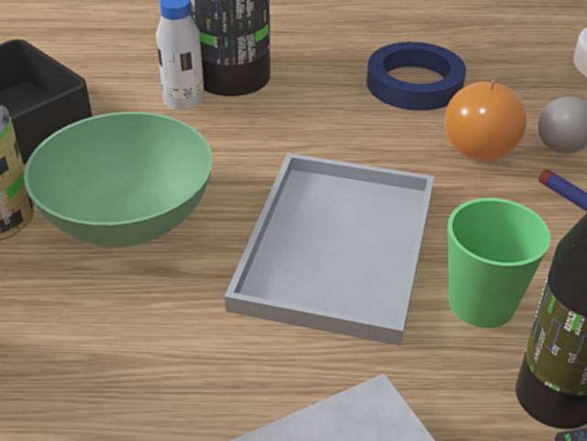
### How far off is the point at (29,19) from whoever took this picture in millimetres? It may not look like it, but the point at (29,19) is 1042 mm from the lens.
1042

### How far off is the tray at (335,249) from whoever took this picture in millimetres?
718

